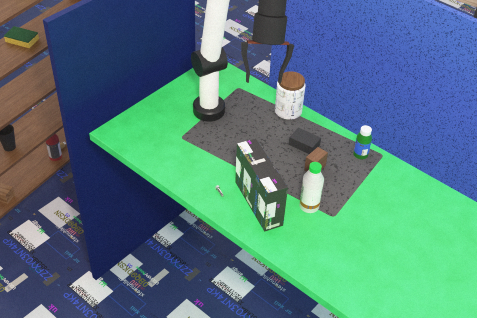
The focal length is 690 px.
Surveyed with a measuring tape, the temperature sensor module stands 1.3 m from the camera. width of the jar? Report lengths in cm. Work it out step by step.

Distance ~ 202.8 cm
Edges: (276, 94), (303, 96)
Size in the image = sqrt((303 - 276)**2 + (96 - 94)**2) = 27 px
Physical size = distance * size in the image / focal length = 202.8 * 27 / 690 = 7.9 cm
